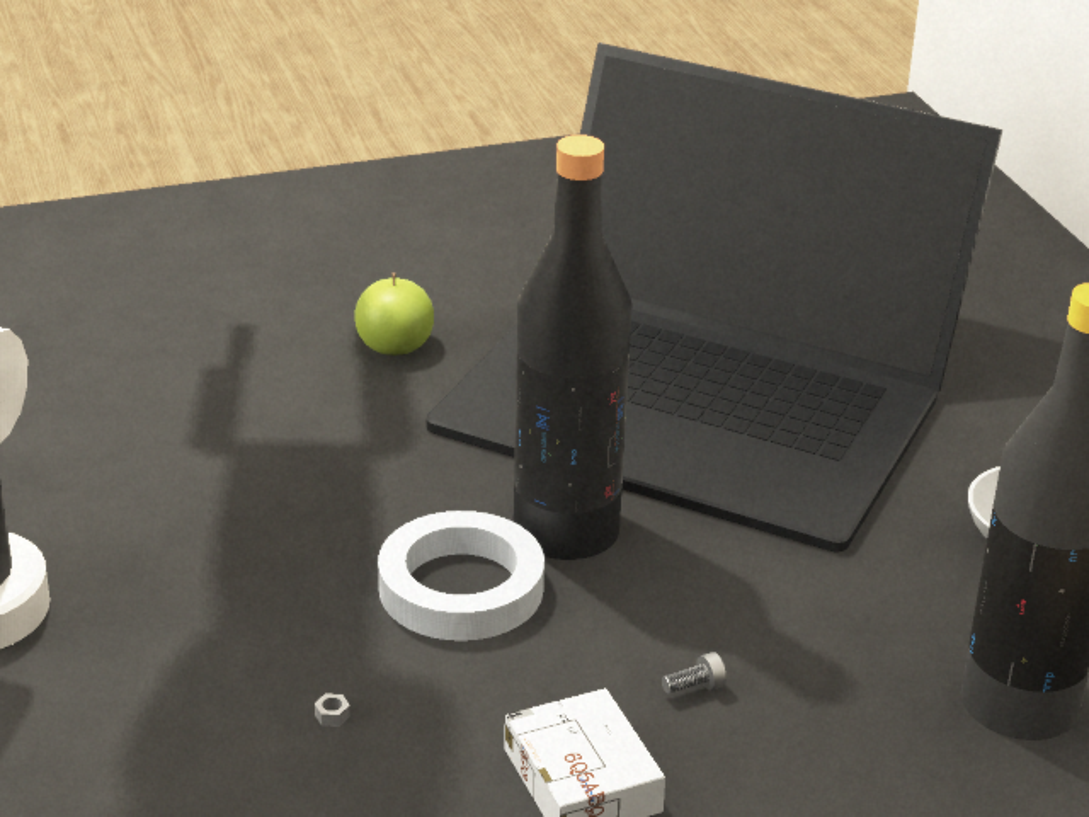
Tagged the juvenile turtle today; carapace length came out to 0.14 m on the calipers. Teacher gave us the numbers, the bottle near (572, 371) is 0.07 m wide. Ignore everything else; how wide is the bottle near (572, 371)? 0.07 m
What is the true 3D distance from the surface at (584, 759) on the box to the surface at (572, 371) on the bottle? 0.25 m
